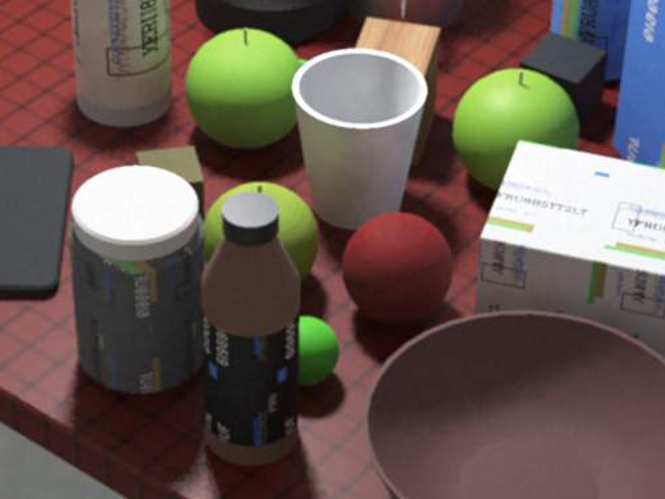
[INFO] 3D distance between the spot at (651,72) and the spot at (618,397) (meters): 0.25
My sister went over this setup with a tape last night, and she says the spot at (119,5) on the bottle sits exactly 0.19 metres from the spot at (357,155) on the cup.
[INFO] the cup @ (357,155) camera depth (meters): 1.36
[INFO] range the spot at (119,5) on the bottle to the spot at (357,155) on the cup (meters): 0.19
